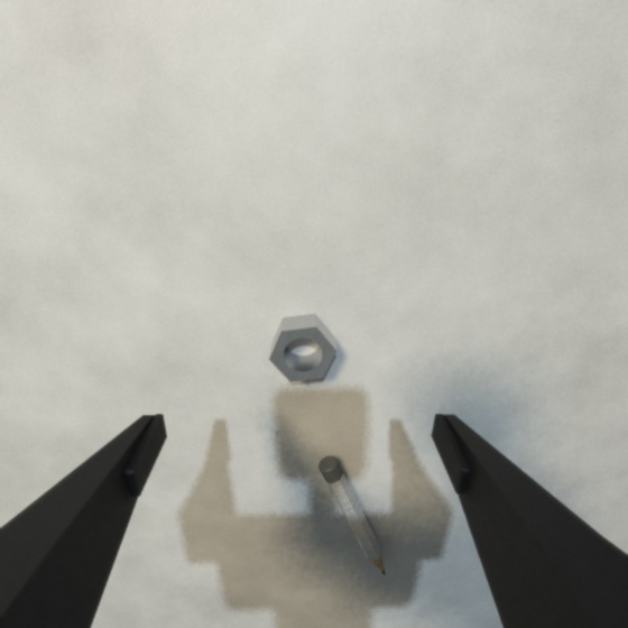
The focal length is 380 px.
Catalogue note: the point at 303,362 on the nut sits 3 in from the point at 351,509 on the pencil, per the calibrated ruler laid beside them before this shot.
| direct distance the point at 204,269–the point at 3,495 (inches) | 5.6 |
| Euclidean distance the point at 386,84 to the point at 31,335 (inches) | 5.6 |
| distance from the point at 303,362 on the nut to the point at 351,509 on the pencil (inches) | 3 |
